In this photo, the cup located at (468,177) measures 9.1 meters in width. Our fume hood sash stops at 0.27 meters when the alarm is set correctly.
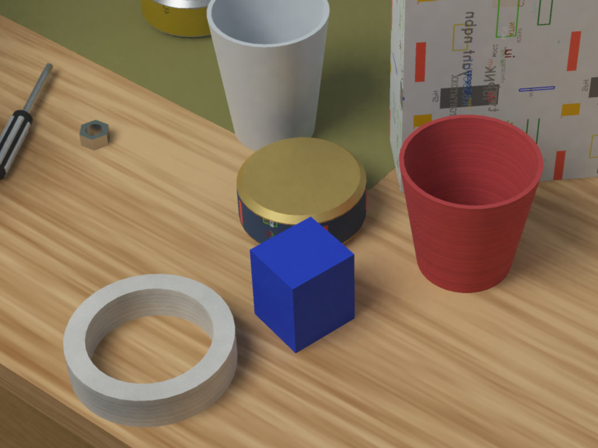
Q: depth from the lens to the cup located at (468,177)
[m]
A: 0.918 meters.
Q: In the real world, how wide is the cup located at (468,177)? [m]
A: Roughly 0.08 meters. The 9.1 meters figure must have the wrong number or unit.
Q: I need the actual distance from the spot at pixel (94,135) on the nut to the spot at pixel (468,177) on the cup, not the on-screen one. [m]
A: 0.277 meters.
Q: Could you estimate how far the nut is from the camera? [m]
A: 1.015 meters.
